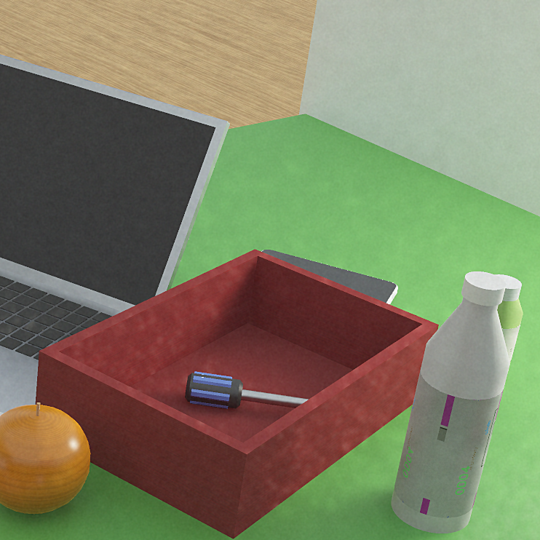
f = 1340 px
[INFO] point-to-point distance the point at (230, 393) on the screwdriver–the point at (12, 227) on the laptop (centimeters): 31.8
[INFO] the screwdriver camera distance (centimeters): 113.3
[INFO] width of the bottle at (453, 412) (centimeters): 6.2
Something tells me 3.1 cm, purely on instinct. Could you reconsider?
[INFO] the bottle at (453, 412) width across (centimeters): 6.2
